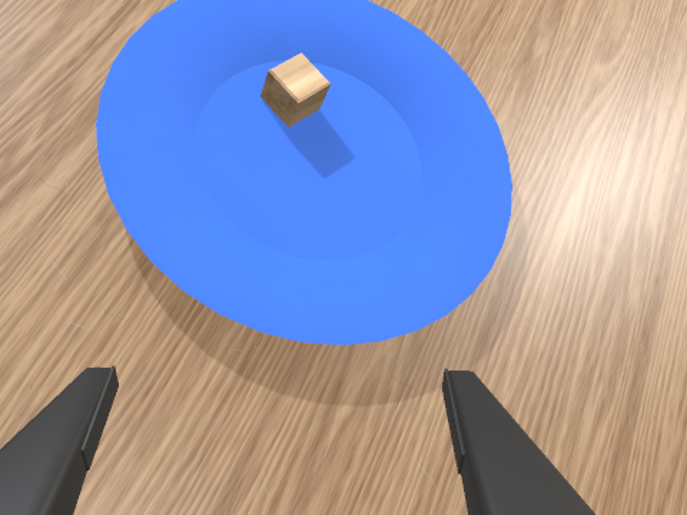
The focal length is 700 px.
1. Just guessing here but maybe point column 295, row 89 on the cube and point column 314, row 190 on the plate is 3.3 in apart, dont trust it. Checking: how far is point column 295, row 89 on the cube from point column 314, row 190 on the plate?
1.7 in
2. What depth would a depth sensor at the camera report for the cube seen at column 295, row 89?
11.2 in
